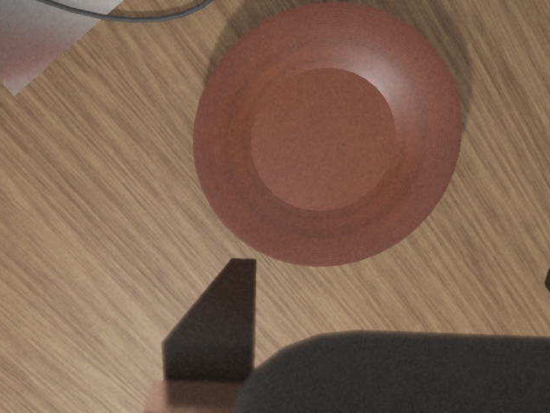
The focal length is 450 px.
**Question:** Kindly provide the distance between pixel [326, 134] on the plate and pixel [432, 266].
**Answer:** roughly 13.6 cm

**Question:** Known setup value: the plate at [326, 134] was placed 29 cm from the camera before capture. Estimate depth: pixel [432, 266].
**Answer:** roughly 33.1 cm

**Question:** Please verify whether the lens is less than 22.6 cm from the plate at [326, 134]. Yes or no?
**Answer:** no

